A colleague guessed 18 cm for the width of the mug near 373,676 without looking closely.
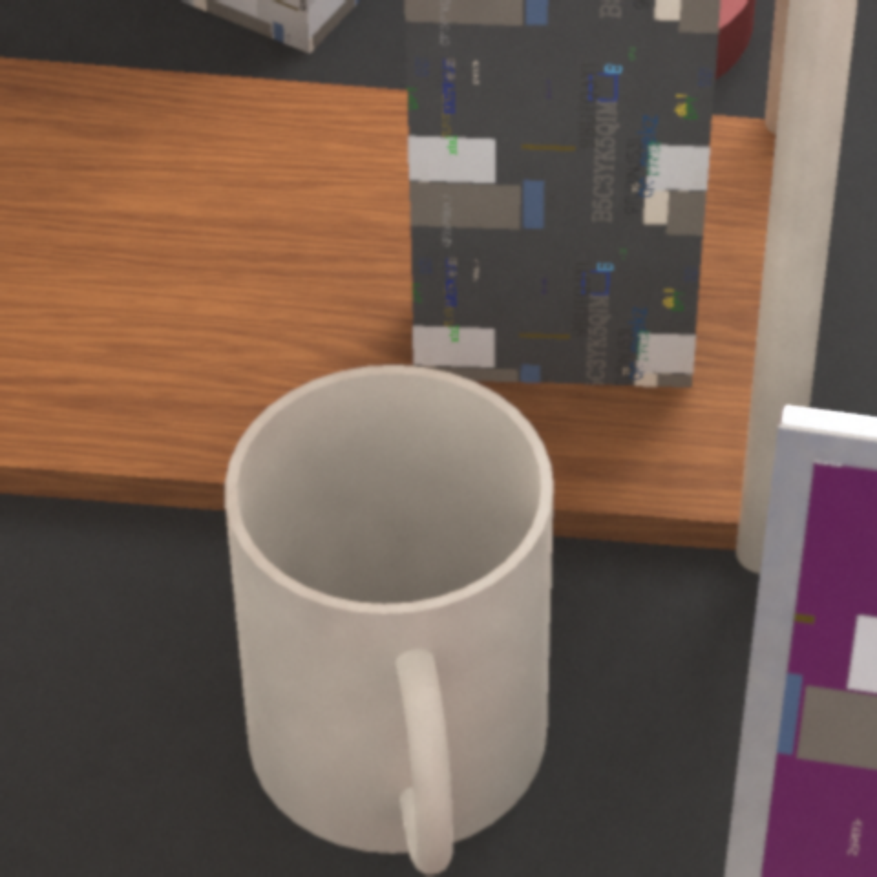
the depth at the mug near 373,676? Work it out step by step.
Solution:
Physical span ≈ 8.3 cm
Edge pixels: (236, 614), (549, 622)
Apparent span = sqrt((549 - 236)^2 + (622 - 614)^2) = 313 px
Focal length ≈ 3110 px
Distance from the camera = focal length * physical span / apparent span = 3110 * 8.3 / 313 = 82.5 cm
